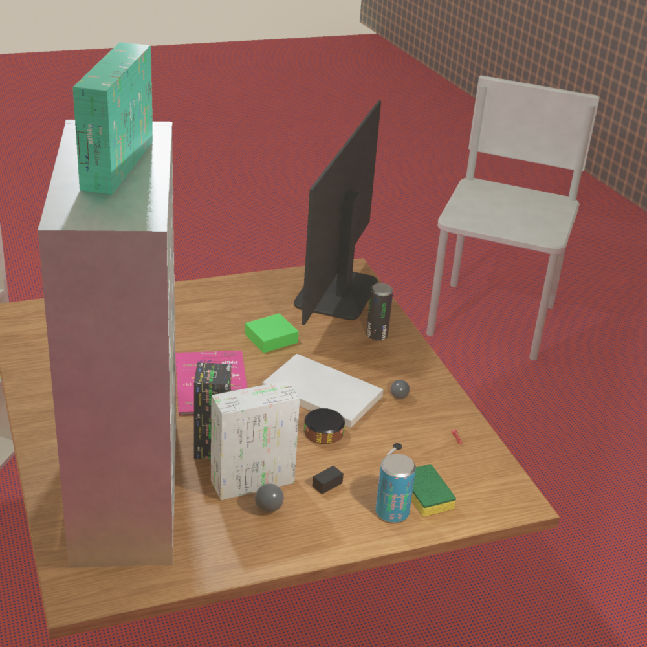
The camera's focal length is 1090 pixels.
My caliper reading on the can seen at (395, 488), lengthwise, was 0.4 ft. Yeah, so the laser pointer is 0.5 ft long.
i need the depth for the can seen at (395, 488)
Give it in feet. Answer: 6.1 ft.
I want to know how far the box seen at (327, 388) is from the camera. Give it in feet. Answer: 7.2 ft.
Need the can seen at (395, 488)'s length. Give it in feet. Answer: 0.4 ft.
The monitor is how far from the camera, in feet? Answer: 7.9 ft.
